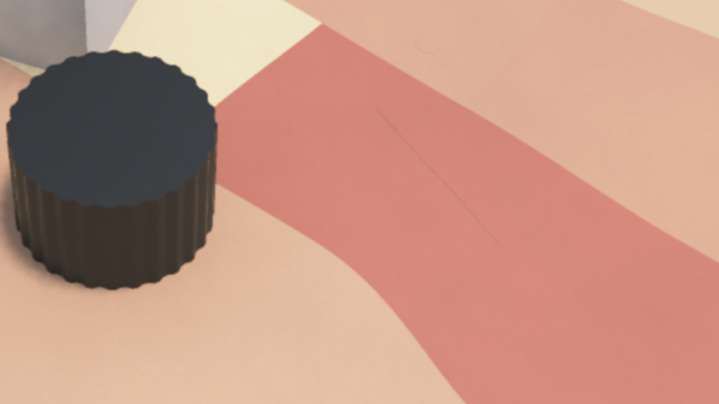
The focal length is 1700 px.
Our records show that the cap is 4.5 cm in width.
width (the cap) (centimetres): 4.5
